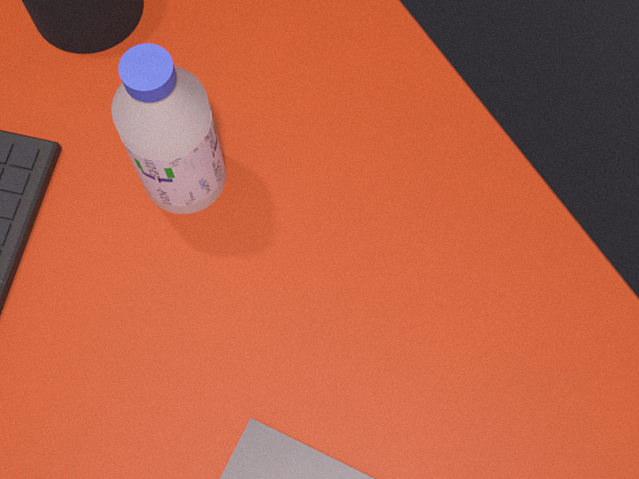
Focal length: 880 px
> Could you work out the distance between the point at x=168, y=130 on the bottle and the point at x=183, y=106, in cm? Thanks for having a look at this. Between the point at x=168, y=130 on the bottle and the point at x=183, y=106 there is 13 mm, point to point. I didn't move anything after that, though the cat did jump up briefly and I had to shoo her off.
1.3
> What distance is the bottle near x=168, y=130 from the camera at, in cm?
39.9
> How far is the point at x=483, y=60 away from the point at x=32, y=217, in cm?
56.7
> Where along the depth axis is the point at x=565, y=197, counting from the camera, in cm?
91.2
